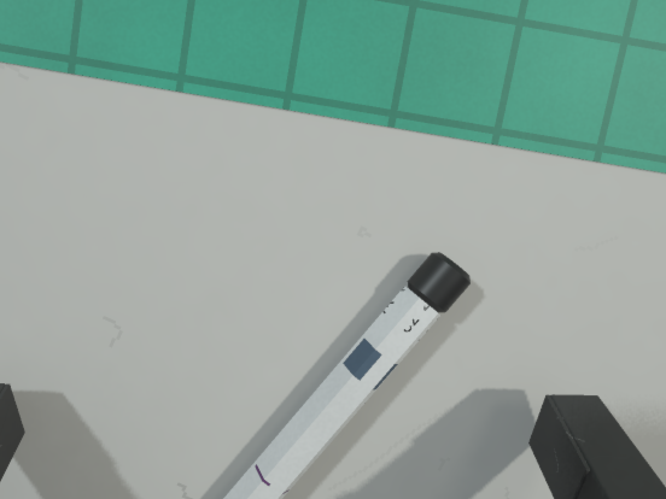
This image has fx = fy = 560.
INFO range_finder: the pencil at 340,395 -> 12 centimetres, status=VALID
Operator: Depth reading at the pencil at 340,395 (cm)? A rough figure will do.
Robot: 12 centimetres
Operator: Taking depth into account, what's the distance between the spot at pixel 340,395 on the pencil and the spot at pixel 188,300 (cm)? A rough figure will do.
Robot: about 4 centimetres
